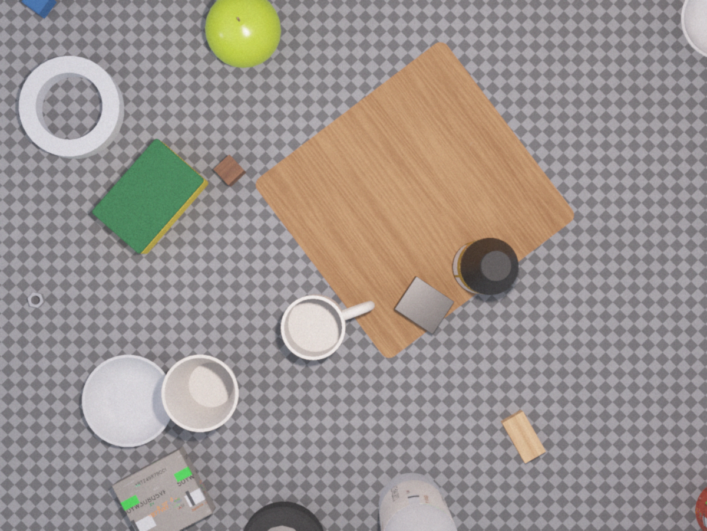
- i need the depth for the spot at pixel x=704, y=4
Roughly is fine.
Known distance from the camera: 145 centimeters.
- 145 centimeters.
